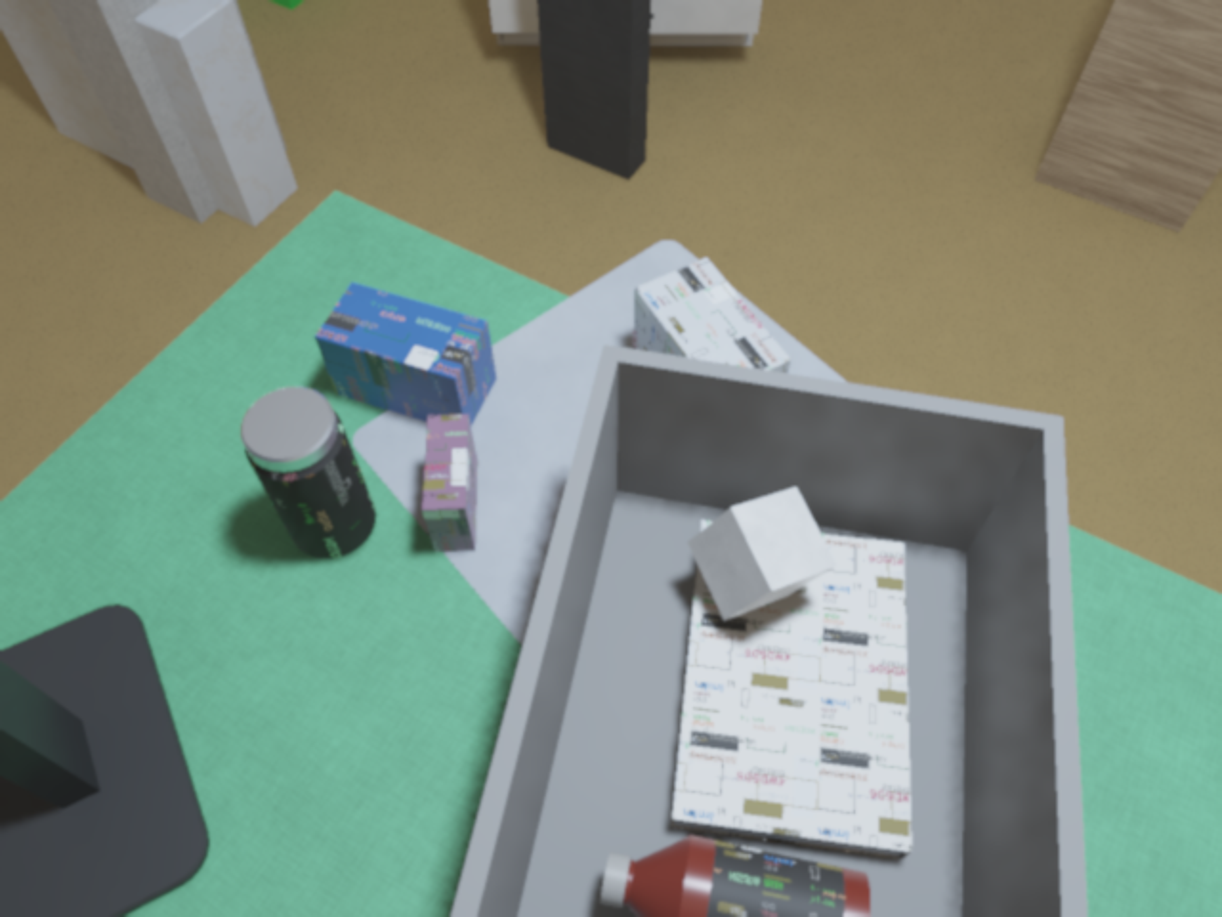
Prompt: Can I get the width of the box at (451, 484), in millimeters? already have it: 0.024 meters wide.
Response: 24

